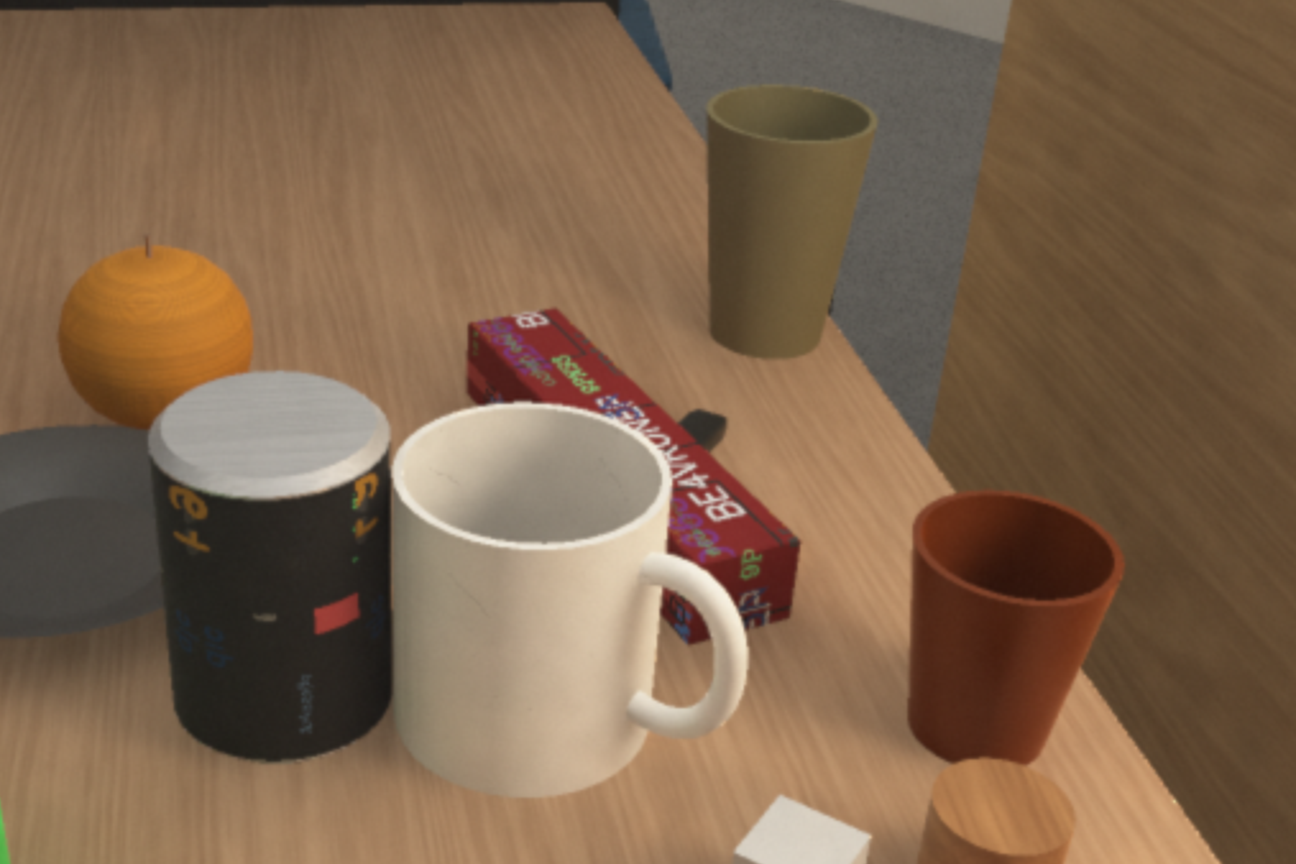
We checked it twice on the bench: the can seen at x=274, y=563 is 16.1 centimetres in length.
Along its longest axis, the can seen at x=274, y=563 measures 16.1 centimetres.
